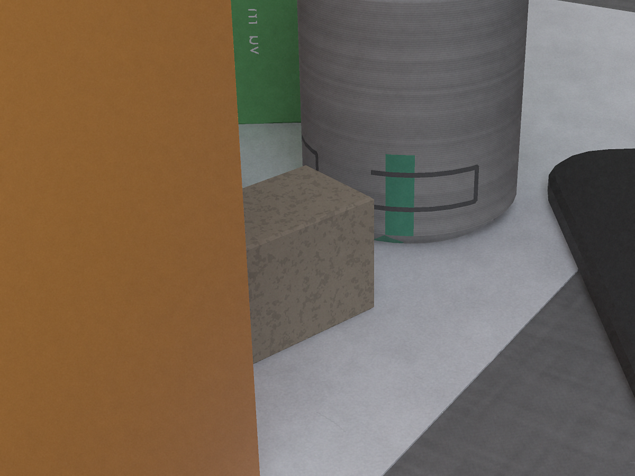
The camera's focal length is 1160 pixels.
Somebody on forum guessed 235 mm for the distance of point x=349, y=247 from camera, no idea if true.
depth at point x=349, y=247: 326 mm
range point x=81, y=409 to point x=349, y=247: 150 mm
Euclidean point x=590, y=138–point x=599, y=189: 66 mm
